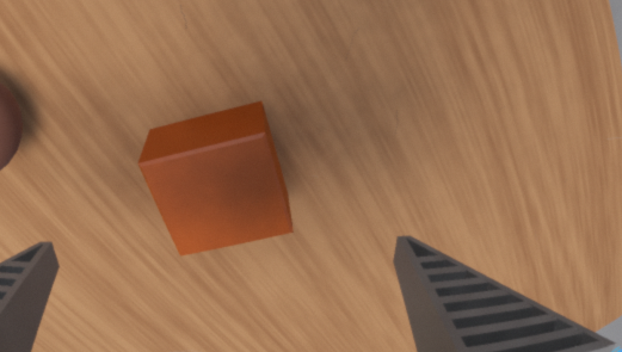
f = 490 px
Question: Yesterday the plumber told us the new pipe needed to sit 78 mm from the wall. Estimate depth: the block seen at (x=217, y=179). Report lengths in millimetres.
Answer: It's 165 mm away.

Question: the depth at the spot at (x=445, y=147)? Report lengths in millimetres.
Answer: Maybe 204 mm.

